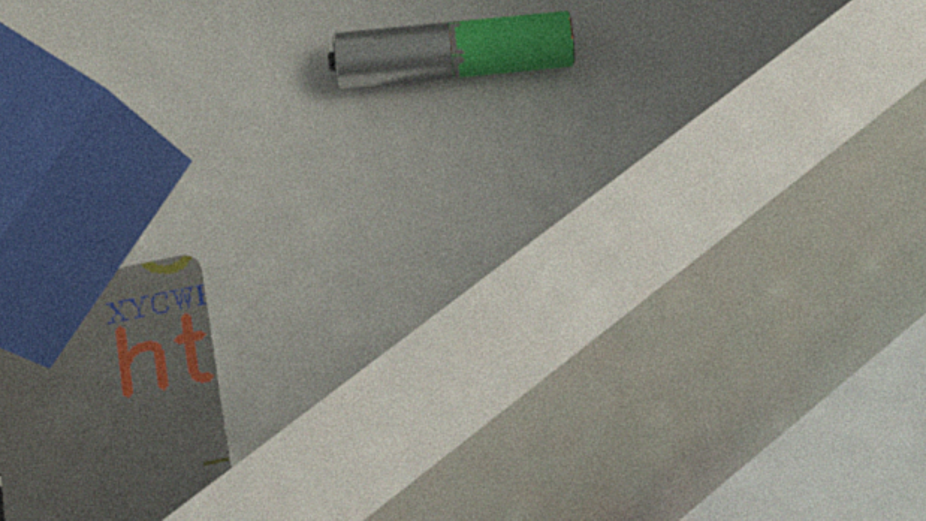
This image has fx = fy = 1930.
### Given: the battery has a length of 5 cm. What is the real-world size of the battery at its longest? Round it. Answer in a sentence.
The answer is 5 cm.

